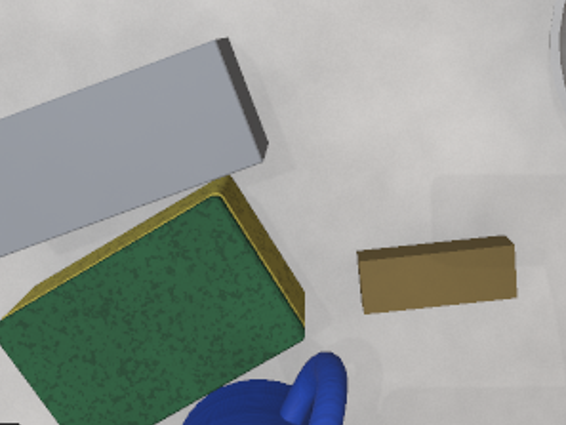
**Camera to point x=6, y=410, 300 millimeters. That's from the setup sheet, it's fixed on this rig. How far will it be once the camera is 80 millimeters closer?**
220 millimeters

